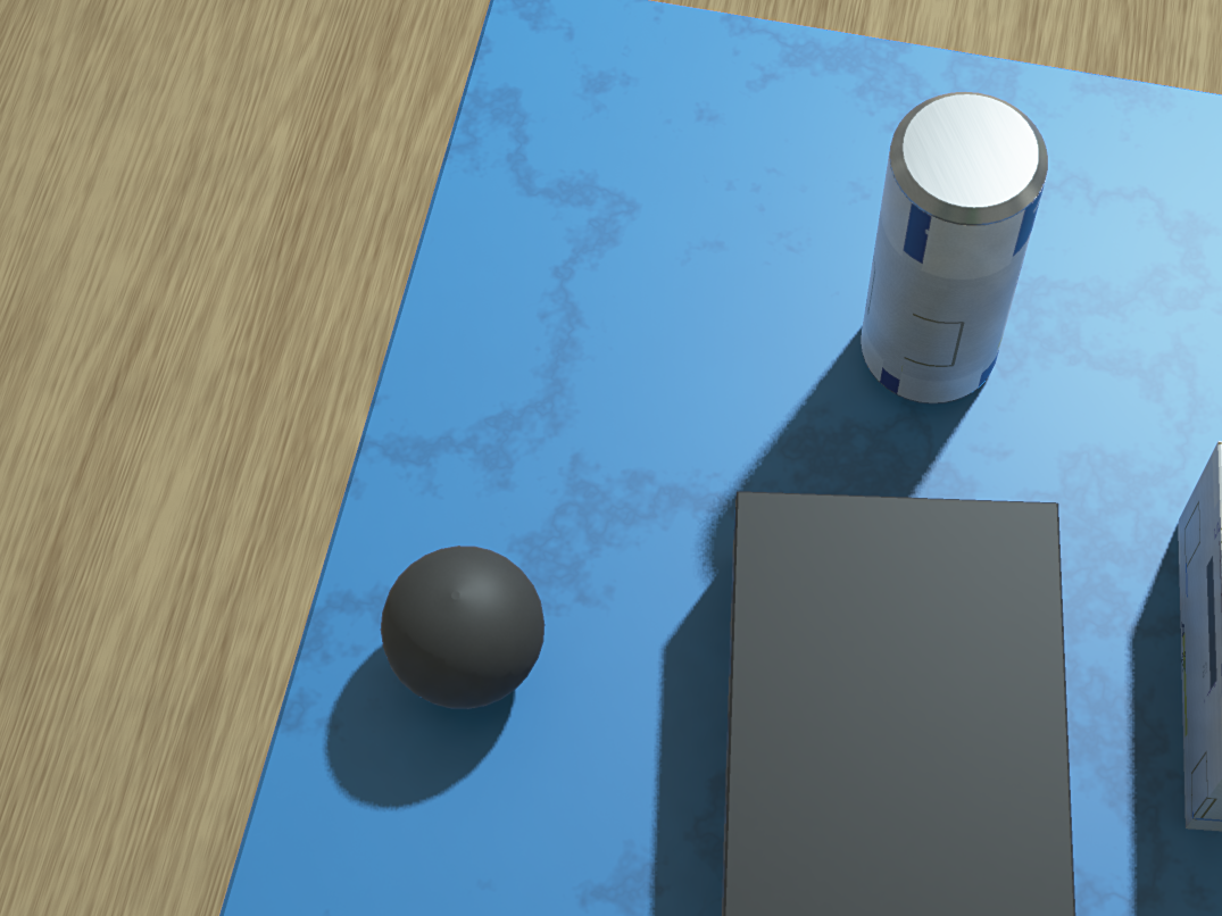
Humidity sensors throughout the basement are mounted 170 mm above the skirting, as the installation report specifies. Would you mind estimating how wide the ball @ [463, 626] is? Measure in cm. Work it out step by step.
Depth: about 73.6 cm
Edges: (381, 627), (543, 627)
Apparent span = 543 - 381 = 162 px
Focal length: about 2150 px
Physical span = depth * apparent span / focal length = 73.6 * 162 / 2150 = 5.5 cm
